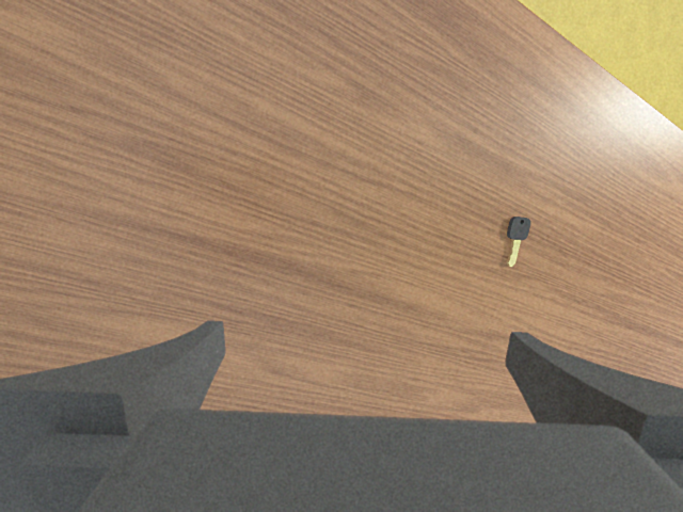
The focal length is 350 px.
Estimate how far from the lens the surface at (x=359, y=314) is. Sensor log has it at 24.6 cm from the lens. 24.6 cm
